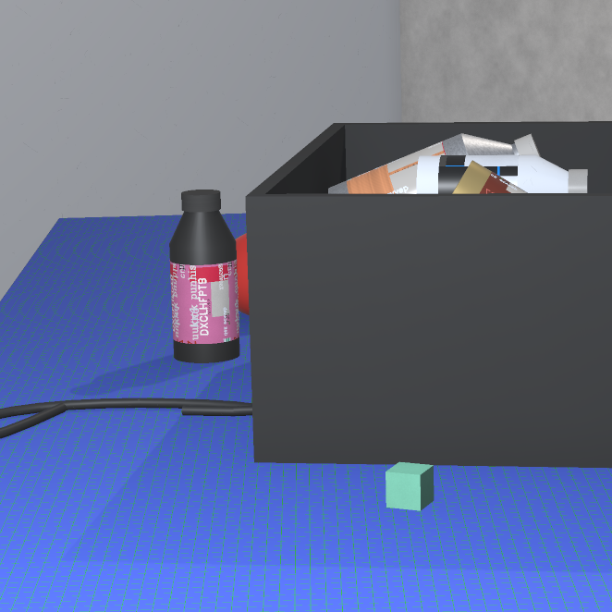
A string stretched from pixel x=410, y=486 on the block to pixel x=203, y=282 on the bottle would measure 0.414 meters.
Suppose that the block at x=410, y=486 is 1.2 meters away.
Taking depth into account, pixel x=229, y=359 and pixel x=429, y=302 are 0.346 meters apart.
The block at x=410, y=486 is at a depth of 1.2 meters.
